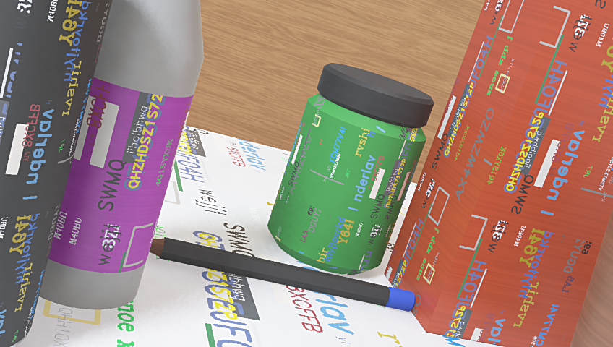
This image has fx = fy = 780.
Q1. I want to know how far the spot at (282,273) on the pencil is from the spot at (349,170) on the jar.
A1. approximately 5.9 centimetres

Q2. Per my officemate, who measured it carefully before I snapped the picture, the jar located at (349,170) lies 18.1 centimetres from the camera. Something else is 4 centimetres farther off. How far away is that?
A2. 22.1 centimetres

